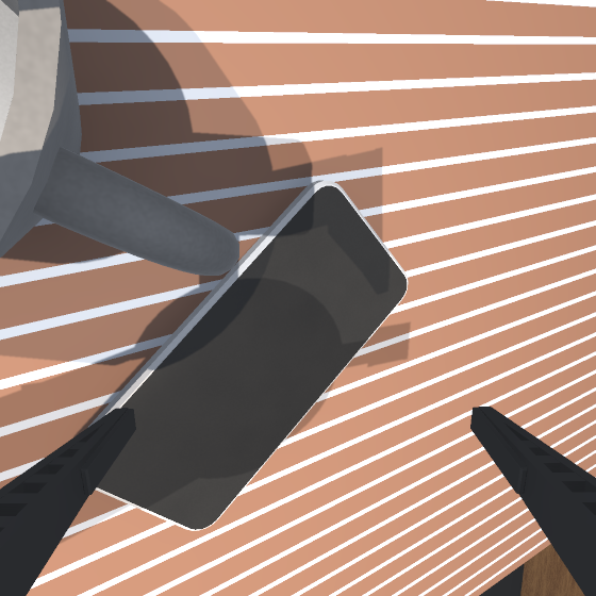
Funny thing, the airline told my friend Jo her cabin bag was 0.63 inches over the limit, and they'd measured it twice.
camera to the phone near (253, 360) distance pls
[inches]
about 7 inches

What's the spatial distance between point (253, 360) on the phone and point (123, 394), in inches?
about 2 inches

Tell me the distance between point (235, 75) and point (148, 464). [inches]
about 6 inches

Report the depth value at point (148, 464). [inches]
about 6 inches

